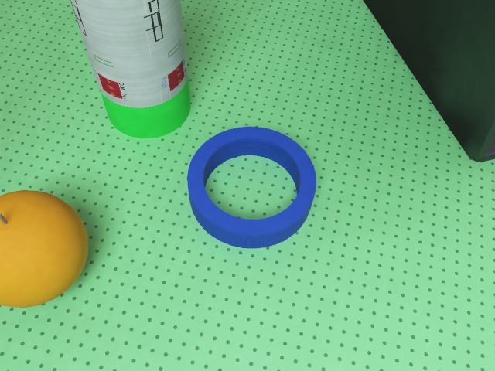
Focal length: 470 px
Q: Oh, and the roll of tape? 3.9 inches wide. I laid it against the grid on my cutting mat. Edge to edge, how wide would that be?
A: 3.9 inches
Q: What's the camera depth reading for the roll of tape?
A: It's 15.7 inches away.
